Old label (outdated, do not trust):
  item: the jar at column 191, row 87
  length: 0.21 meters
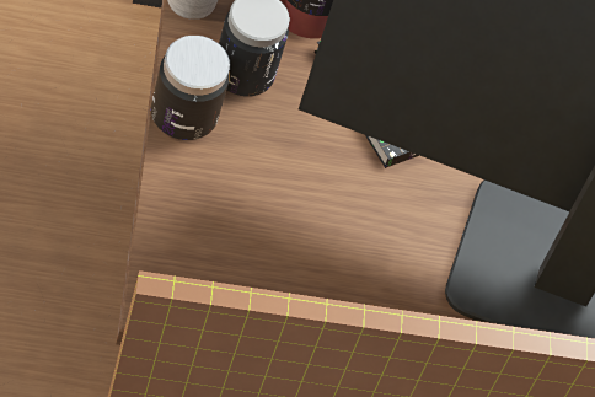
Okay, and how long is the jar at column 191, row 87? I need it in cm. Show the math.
Depth ≈ 212.3 cm
Opposite edges: (178, 138), (203, 37)
Size in pixels = √((203 − 178)² + (138 − 37)²) = 104 px
Focal length ≈ 2160 px
True size = depth × size in pixels ÷ focal length = 212.3 × 104 ÷ 2160 = 10.2 cm
